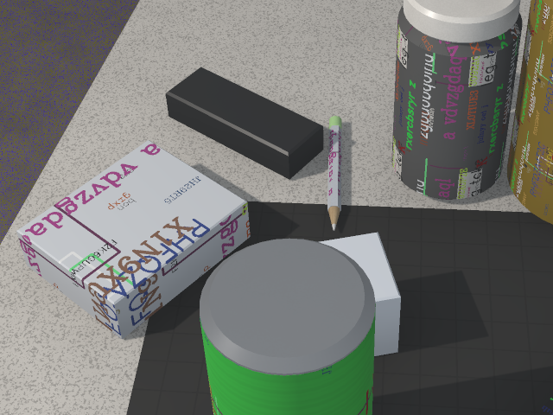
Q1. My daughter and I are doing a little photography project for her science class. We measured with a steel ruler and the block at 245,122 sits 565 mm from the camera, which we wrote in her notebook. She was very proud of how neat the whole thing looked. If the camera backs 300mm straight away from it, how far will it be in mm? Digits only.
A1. 865

